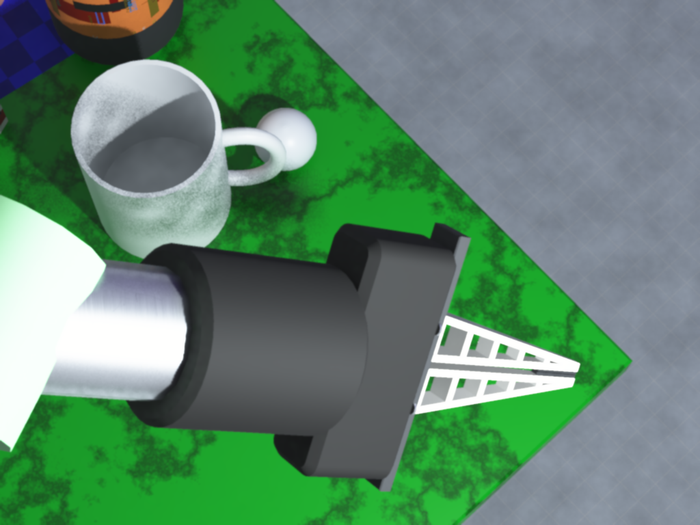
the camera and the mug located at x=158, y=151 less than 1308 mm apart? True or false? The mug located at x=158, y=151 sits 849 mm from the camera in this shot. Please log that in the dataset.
true
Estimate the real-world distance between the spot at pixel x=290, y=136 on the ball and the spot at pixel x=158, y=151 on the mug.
approx. 75 mm
